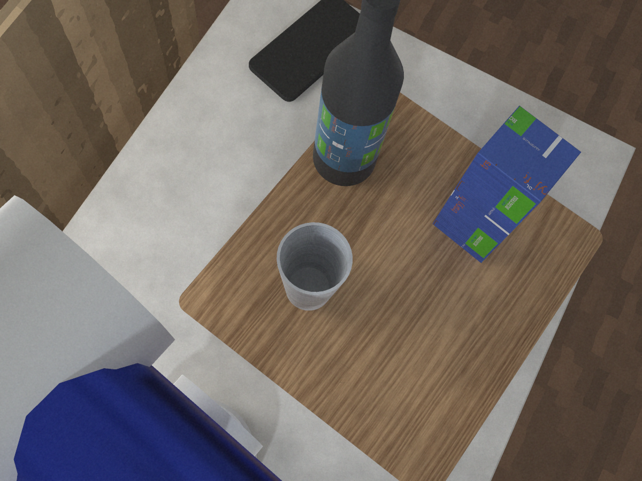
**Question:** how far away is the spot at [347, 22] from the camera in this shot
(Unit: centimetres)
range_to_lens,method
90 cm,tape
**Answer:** 90

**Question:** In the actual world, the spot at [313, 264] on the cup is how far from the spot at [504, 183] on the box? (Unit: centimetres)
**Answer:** 23.4

